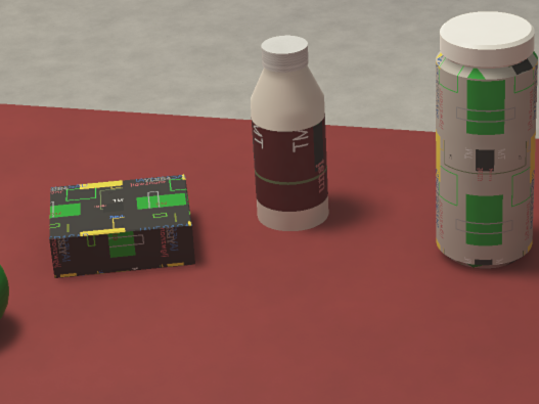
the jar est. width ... 60 mm
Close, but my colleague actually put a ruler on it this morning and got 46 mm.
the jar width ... 46 mm
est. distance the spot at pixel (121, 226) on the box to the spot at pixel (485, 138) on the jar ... 183 mm
